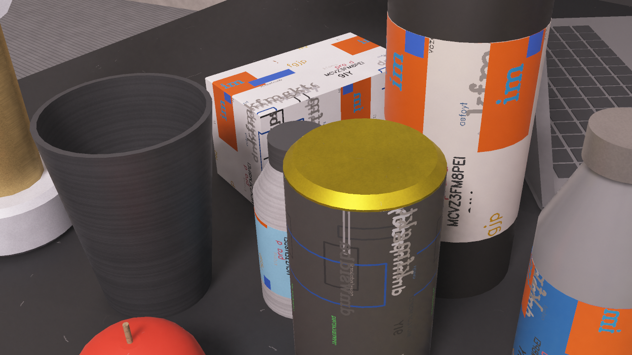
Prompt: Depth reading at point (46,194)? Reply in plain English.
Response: Point (46,194) sits about 41 cm away.

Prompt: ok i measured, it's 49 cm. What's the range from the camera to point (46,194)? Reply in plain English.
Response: The depth is 49 cm.

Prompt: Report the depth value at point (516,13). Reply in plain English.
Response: It's 34.1 cm away.

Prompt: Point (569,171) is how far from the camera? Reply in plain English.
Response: The camera is 53.9 cm from point (569,171).

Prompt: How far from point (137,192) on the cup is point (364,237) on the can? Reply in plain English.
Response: 13.8 cm

